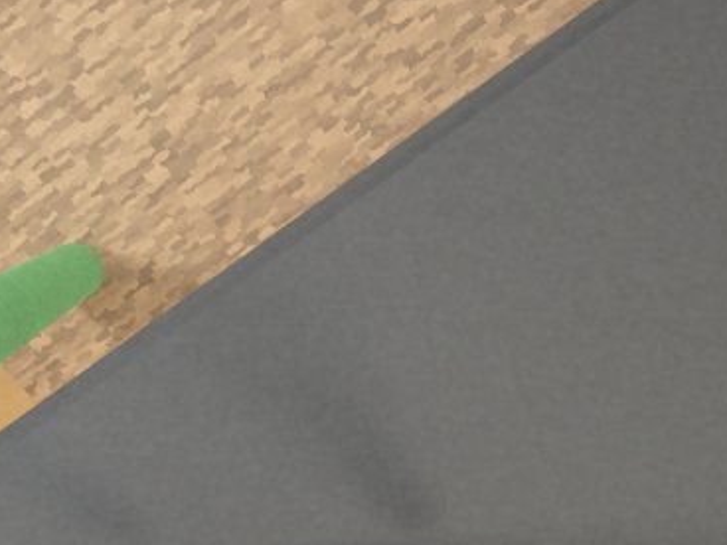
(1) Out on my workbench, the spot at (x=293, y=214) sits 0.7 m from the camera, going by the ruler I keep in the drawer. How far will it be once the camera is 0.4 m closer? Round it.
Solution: 0.3 m.
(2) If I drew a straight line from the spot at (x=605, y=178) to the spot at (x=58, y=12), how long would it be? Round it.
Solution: 0.69 m.
